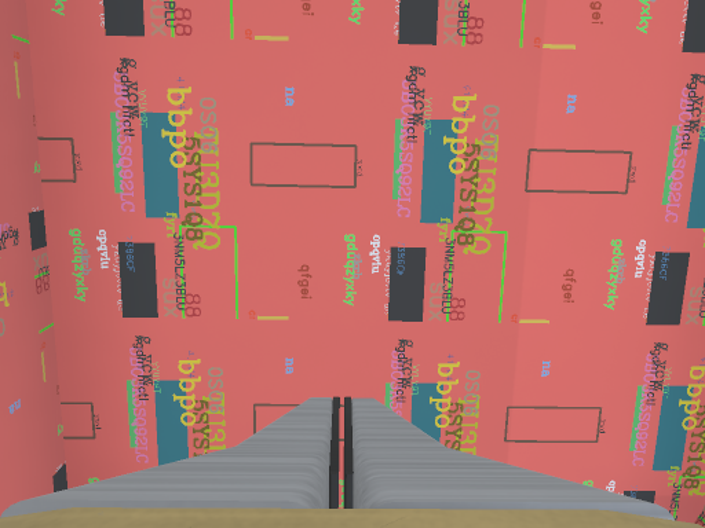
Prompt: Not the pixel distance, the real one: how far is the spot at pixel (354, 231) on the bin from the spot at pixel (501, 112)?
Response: 6.2 centimetres

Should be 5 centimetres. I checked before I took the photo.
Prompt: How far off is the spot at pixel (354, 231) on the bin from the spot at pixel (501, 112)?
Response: 5 centimetres

